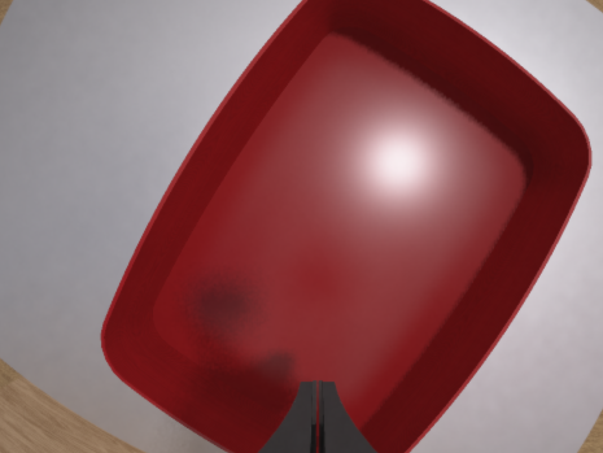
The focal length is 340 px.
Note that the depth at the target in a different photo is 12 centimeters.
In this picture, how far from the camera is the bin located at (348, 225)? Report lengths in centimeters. 25.1 cm
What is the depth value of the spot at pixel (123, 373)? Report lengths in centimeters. 19.5 cm
